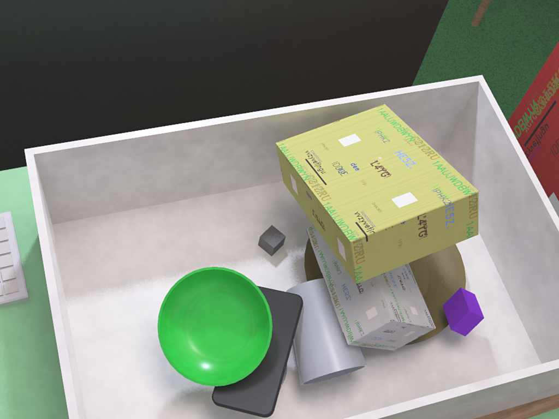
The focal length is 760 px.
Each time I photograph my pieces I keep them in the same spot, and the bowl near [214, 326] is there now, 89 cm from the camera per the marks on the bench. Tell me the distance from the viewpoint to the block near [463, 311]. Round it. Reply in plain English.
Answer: The camera is separated from the block near [463, 311] by 96 cm.
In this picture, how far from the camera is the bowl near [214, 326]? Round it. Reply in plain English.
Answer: In camera coordinates, the bowl near [214, 326] has a depth of 89 cm.
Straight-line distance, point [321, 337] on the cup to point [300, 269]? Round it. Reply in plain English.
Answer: Between point [321, 337] on the cup and point [300, 269], the distance is 15 cm.
